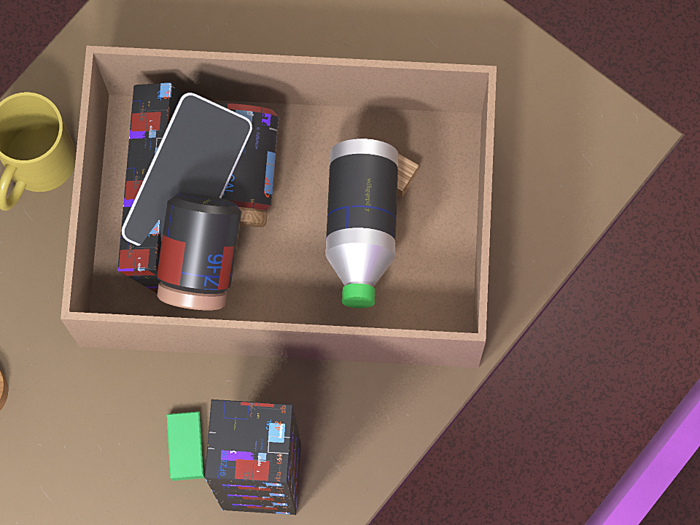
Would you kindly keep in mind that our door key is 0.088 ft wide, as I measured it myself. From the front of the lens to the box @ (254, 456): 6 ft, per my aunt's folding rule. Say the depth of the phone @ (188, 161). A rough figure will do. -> The camera is 7 ft from the phone @ (188, 161).
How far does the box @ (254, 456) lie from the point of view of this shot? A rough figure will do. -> The depth is 6 ft.
